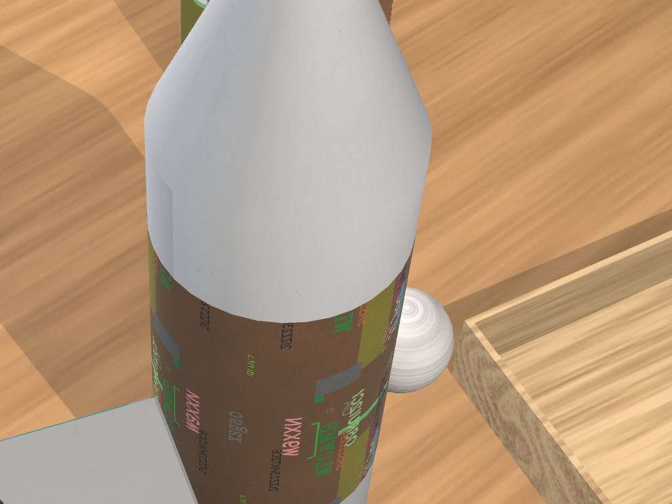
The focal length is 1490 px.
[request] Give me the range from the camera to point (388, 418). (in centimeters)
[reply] about 55.9 cm
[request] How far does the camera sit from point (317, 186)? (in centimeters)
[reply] about 36.4 cm
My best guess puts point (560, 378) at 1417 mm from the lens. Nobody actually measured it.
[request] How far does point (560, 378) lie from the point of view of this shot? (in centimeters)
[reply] about 57.3 cm
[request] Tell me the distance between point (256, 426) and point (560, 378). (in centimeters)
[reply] about 17.5 cm
